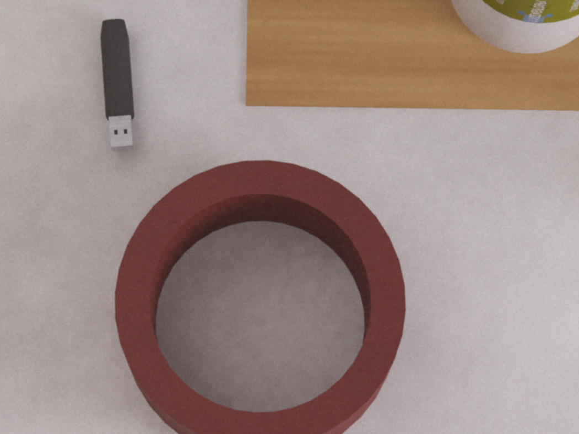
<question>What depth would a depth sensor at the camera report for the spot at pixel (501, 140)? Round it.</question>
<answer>The camera is separated from the spot at pixel (501, 140) by 83 cm.</answer>
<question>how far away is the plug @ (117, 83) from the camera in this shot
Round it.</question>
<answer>The depth of the plug @ (117, 83) is 82 cm.</answer>
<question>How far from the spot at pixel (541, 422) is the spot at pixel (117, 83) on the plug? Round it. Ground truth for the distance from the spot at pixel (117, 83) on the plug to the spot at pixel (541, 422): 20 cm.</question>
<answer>Measured in 3D, the distance from the spot at pixel (117, 83) on the plug to the spot at pixel (541, 422) is 20 cm.</answer>
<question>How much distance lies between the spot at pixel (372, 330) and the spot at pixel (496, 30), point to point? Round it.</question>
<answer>Between the spot at pixel (372, 330) and the spot at pixel (496, 30), the distance is 13 cm.</answer>
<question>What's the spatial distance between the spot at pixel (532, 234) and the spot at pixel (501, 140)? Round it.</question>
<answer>A string stretched from the spot at pixel (532, 234) to the spot at pixel (501, 140) would measure 4 cm.</answer>
